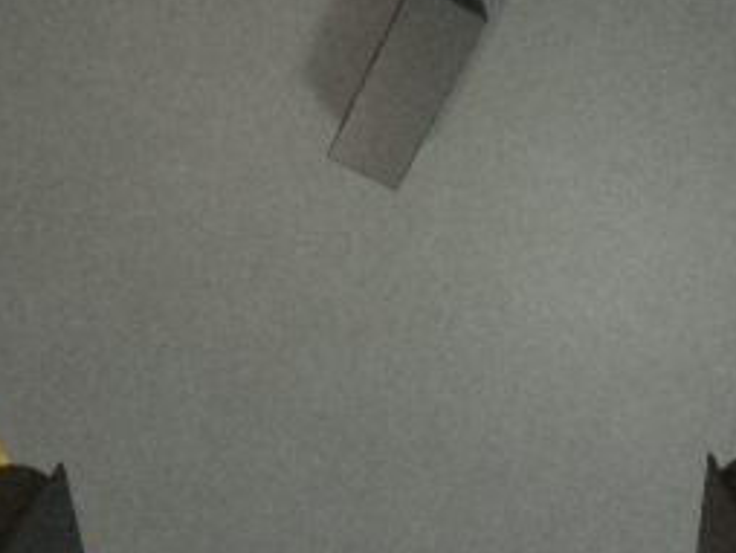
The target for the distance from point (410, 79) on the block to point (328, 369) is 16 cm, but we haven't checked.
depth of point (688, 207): 45.2 cm
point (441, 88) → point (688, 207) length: 15 cm
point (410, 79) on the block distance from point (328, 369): 18.2 cm
